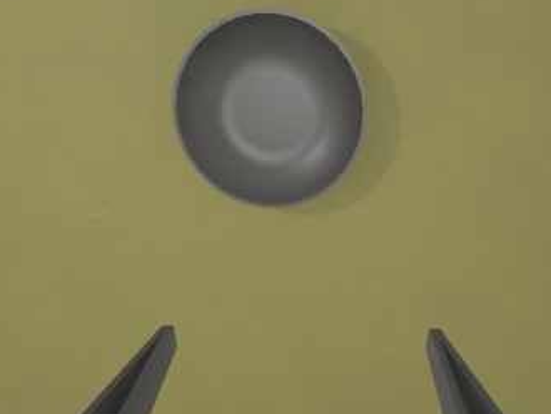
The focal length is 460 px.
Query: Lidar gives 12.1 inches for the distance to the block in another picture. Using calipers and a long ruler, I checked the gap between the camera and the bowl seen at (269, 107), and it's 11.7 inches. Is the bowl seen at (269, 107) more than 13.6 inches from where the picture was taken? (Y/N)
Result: N
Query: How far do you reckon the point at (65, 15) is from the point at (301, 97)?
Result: 5.8 inches
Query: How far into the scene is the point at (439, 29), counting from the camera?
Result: 10.8 inches
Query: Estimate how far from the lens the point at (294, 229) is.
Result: 12.9 inches
